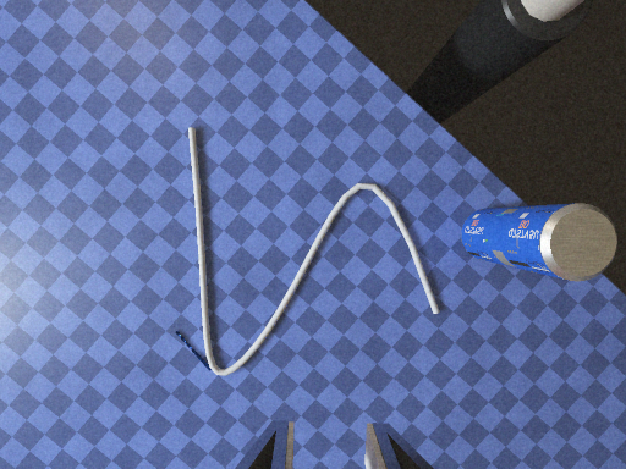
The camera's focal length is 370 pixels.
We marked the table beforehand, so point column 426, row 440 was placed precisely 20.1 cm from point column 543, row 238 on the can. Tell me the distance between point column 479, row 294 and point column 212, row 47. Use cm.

The 3D distance between point column 479, row 294 and point column 212, row 47 comes to 28.8 cm.

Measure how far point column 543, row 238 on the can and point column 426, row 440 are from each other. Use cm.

Point column 543, row 238 on the can and point column 426, row 440 are 20.1 cm apart.

